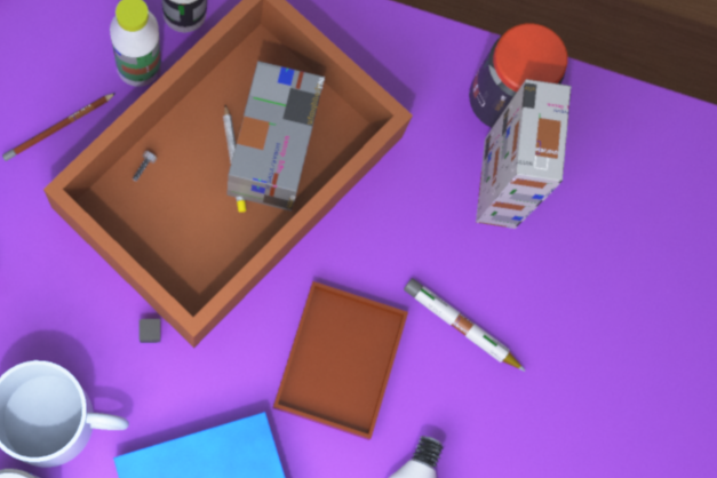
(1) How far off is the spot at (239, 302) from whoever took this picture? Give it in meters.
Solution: 1.34 metres
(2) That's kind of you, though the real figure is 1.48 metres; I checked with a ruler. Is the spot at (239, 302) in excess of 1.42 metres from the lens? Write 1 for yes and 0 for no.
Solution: 1
